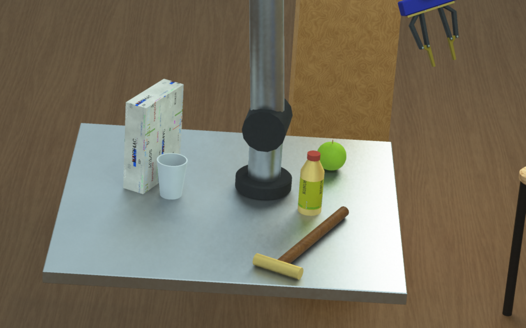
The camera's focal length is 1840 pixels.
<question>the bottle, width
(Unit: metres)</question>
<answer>0.05 m</answer>
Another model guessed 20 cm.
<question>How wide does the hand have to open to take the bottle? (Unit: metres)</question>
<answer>0.05 m</answer>
